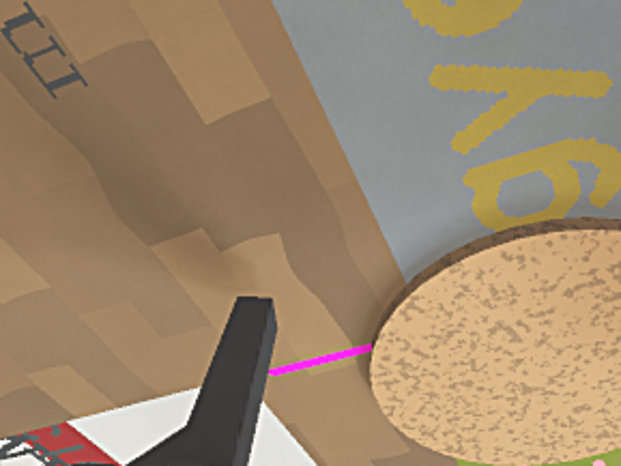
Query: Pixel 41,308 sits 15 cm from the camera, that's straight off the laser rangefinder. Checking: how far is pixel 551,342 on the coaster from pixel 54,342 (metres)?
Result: 0.127
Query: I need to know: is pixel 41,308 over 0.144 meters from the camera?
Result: yes
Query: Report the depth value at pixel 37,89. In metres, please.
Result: 0.112
